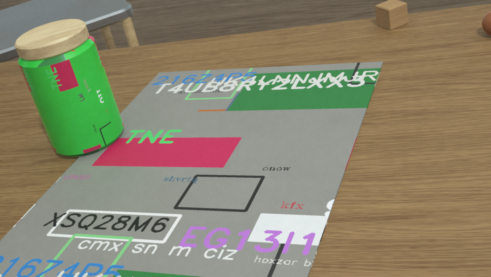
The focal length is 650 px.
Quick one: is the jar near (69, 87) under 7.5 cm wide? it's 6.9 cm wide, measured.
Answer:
Yes
